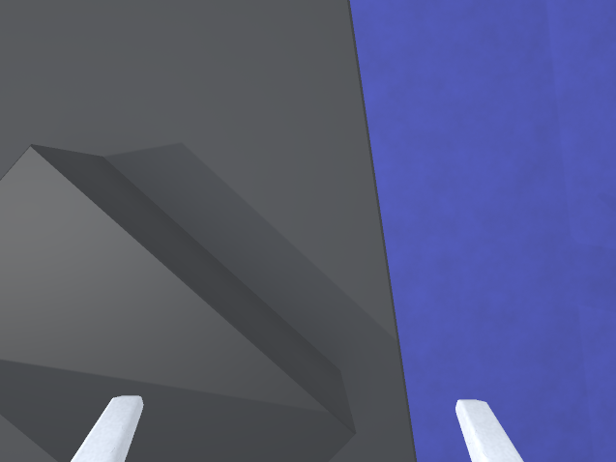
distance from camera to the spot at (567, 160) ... 107 centimeters
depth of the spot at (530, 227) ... 108 centimeters
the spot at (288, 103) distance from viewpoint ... 28 centimeters
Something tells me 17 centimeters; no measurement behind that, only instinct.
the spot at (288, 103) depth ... 28 centimeters
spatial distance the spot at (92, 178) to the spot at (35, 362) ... 10 centimeters
